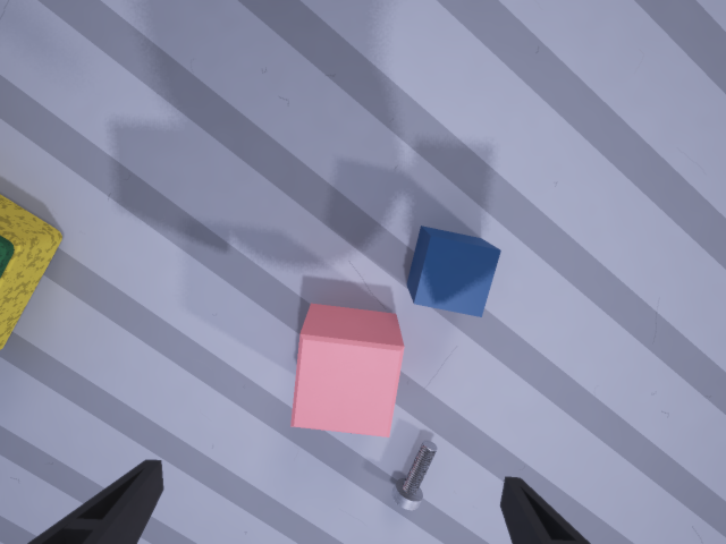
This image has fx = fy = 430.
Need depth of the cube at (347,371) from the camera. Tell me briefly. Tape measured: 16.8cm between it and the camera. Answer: The depth of the cube at (347,371) is 16.8cm.
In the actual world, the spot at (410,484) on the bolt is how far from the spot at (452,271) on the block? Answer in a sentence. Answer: The 3D distance between the spot at (410,484) on the bolt and the spot at (452,271) on the block comes to 11.7cm.
